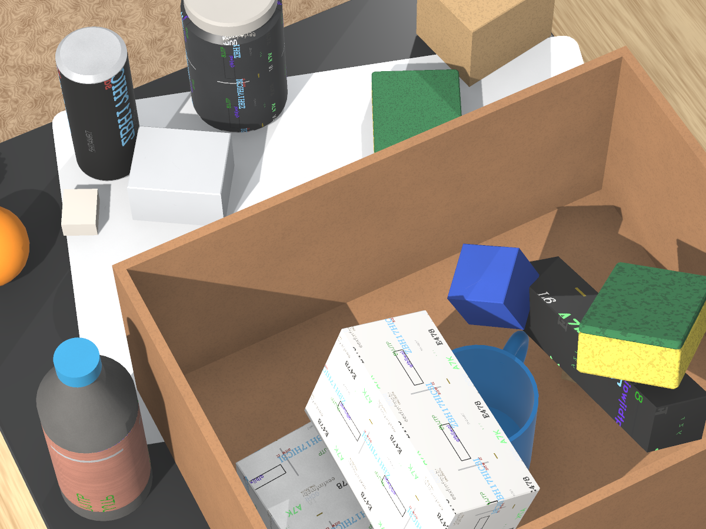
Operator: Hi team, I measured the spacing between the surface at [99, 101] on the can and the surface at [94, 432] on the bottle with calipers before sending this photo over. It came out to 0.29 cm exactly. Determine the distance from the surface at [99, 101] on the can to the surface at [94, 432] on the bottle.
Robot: 0.29 cm can't be right. It looks like about 0.29 m.
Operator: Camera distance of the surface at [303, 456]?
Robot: 1.44 m
